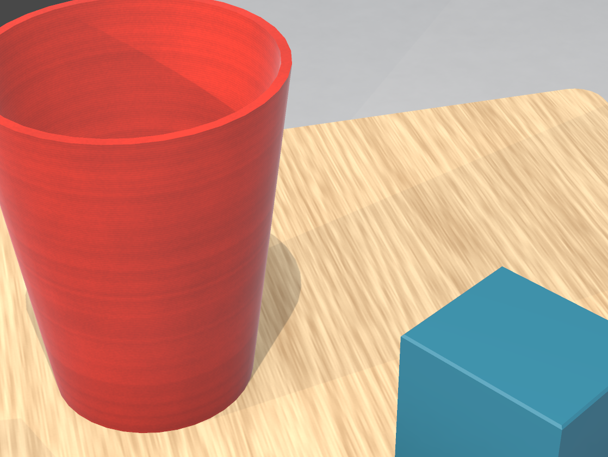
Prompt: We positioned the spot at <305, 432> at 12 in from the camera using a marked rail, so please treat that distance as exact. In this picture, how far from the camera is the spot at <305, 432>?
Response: 12 in

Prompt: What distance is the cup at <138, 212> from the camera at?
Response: 10 in

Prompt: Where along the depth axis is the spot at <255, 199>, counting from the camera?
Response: 11 in

